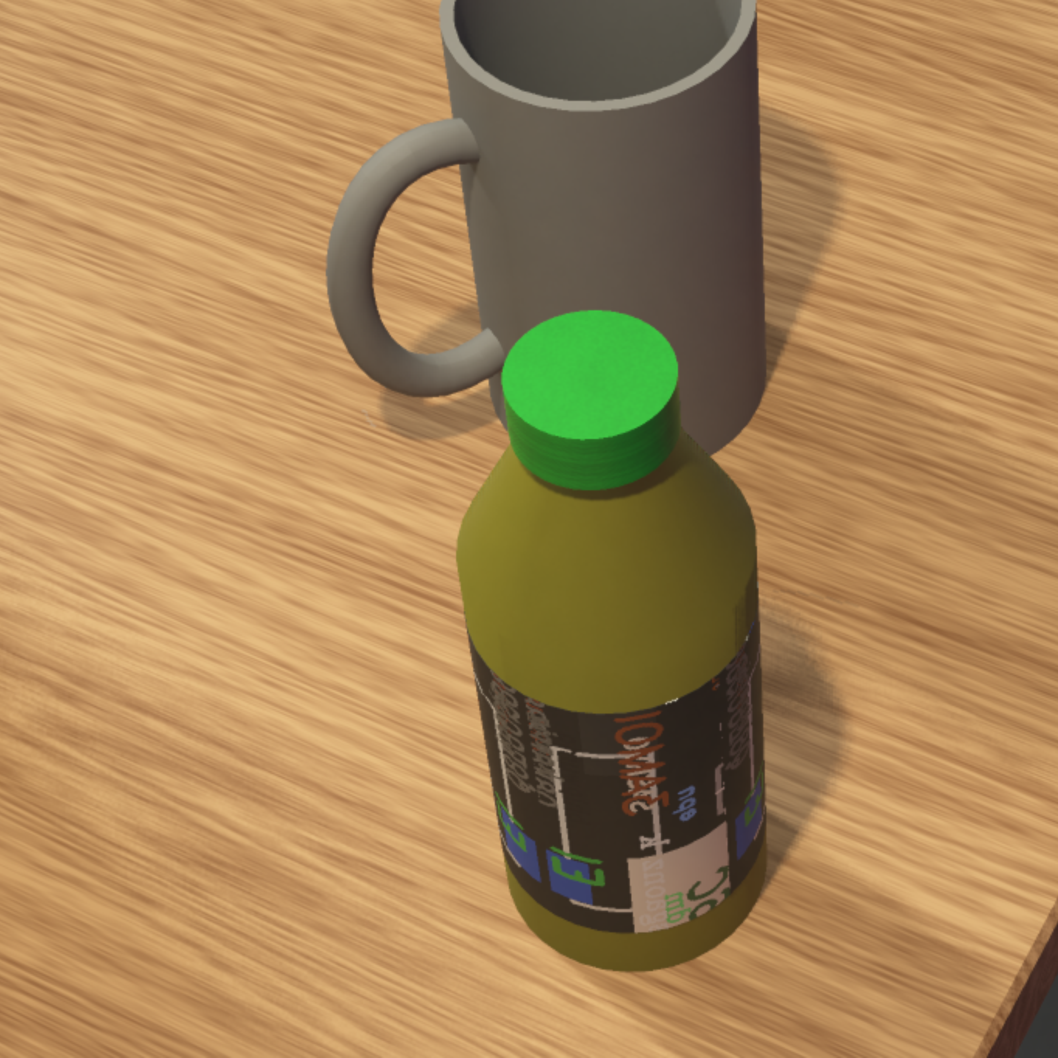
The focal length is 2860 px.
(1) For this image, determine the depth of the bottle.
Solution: Roughly 50.1 centimeters
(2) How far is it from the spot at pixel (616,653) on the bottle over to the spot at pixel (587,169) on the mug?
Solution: Roughly 13.3 centimeters
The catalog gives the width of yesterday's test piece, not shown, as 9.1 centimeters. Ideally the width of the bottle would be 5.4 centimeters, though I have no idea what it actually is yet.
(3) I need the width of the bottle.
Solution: Roughly 5.3 centimeters
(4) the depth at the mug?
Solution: Roughly 59.3 centimeters
